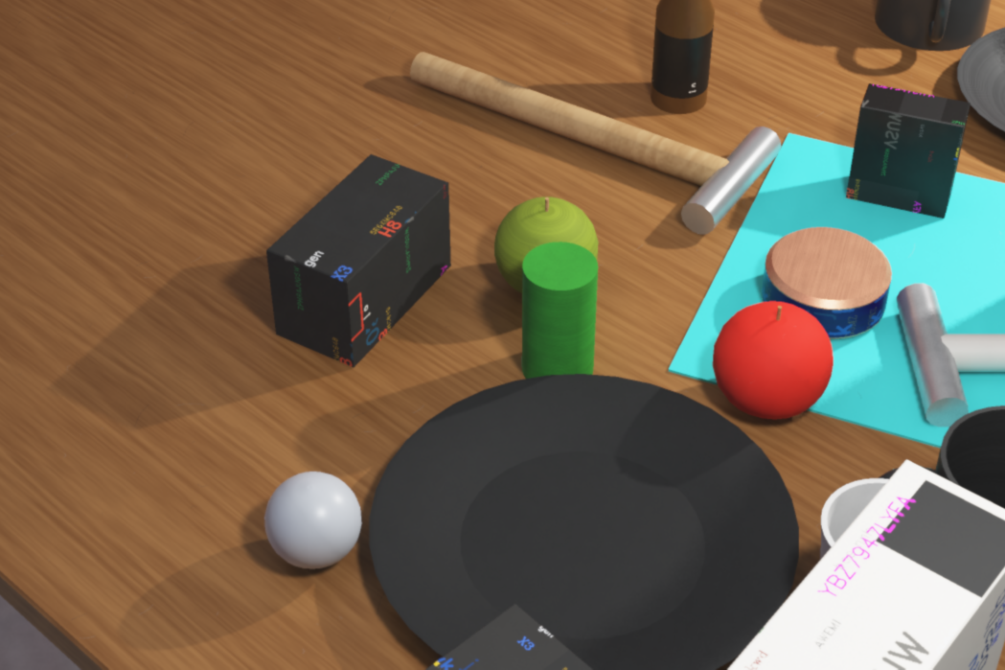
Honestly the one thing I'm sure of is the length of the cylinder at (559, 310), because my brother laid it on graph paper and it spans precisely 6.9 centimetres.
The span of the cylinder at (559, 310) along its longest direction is 6.9 centimetres.
